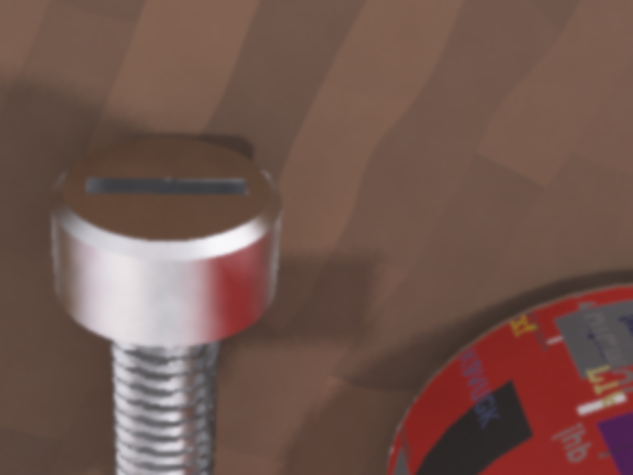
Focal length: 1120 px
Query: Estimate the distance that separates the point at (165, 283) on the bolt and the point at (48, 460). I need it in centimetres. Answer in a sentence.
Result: They're about 6.9 cm apart.
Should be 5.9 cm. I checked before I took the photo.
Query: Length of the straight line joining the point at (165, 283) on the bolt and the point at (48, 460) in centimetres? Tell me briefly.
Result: Based on your figure, 5.9 cm.
